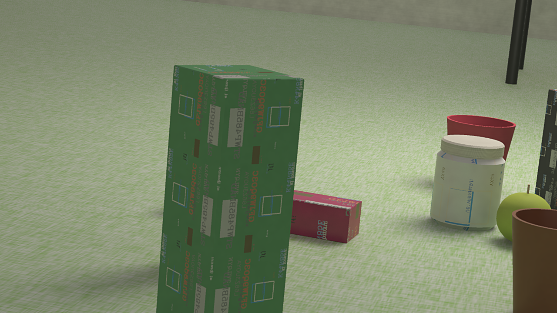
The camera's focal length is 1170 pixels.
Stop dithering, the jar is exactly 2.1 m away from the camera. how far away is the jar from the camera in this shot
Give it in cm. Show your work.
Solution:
Distance from the camera ~ 210.0 cm (from the question)
There's nothing to calculate: the depth is 210.0 cm.
